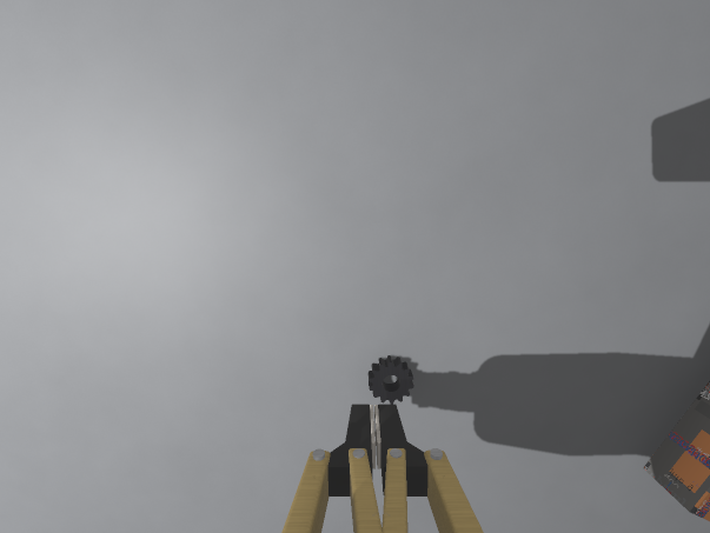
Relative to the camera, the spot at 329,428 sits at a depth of 21.6 cm.
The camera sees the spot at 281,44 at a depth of 17.4 cm.
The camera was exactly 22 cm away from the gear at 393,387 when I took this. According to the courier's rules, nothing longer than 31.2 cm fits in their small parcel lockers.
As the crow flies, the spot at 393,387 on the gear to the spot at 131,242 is 17.3 cm.
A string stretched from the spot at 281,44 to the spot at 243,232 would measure 10 cm.
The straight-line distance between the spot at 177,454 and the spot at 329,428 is 9.9 cm.
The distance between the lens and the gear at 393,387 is 22 cm.
